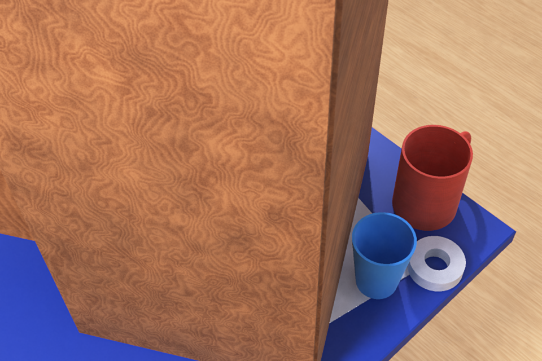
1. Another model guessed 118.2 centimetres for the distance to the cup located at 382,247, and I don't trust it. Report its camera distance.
93.2 centimetres
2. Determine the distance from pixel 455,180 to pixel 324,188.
38.9 centimetres
